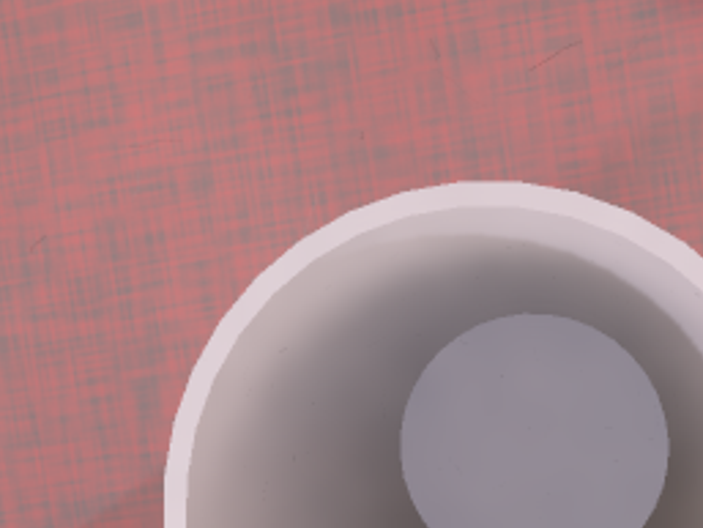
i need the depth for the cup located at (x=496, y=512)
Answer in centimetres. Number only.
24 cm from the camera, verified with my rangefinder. 24
